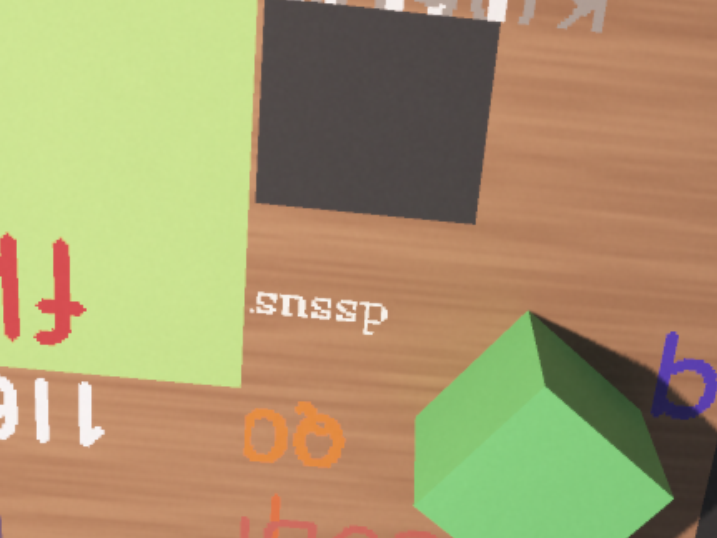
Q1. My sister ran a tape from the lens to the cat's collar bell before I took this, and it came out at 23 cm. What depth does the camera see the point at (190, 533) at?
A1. 20.8 cm.

